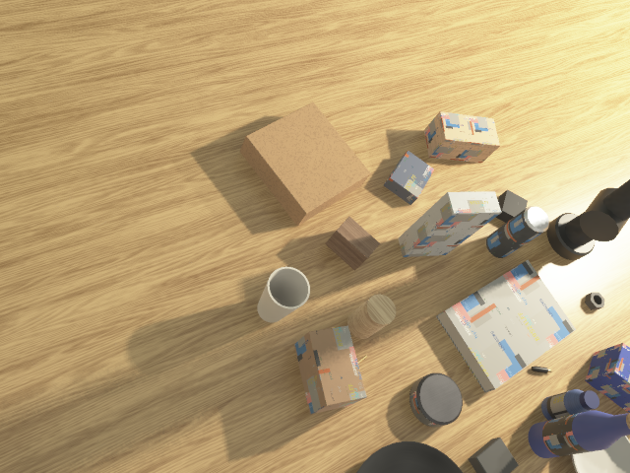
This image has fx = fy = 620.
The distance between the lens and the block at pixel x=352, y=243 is 106.6 cm.
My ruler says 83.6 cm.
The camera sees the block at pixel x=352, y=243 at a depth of 83.6 cm.
